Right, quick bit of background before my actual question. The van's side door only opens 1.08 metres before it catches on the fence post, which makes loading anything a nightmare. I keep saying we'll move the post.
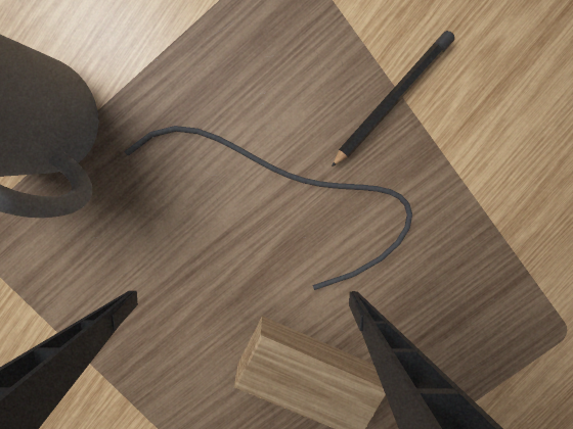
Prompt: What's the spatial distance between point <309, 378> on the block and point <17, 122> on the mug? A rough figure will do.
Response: 0.21 metres or so.

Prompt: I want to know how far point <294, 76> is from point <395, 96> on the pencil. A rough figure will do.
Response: Just about 0.07 metres.

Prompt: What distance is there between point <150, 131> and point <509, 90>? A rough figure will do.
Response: ~0.24 metres

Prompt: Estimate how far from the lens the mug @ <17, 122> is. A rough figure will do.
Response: About 0.14 metres.

